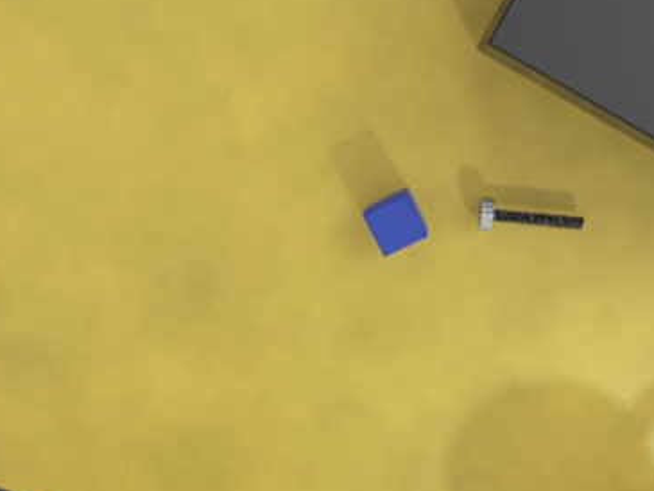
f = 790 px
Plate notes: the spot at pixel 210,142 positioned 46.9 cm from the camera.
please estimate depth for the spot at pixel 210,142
46.9 cm

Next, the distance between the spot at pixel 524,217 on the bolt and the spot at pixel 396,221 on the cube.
7.3 cm

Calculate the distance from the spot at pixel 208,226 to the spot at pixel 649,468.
31.2 cm

